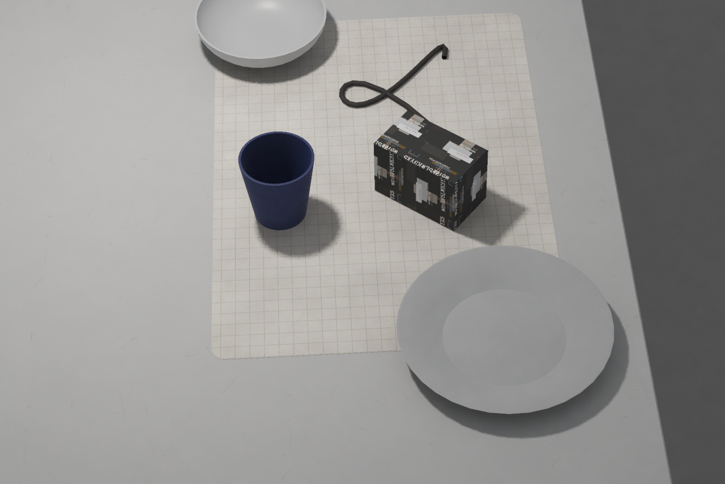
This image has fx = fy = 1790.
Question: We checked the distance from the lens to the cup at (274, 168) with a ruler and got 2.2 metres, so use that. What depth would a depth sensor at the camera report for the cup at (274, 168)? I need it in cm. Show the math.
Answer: Distance from the camera = 220.0 cm (your figure)
So the depth is 220.0 cm.
